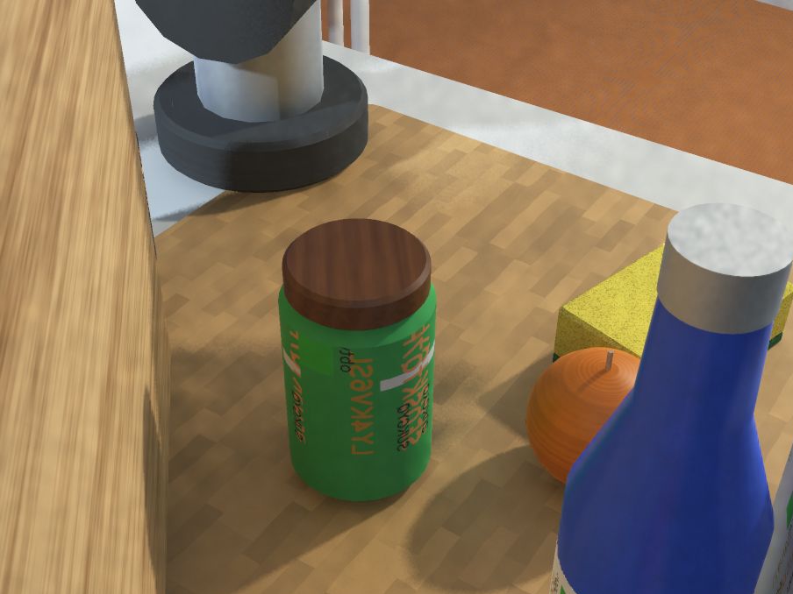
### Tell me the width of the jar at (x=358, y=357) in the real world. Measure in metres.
0.062 metres

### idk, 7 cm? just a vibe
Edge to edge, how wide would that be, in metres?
0.062 metres

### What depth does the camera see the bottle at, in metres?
0.293 metres

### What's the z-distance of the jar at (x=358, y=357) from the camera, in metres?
0.445 metres

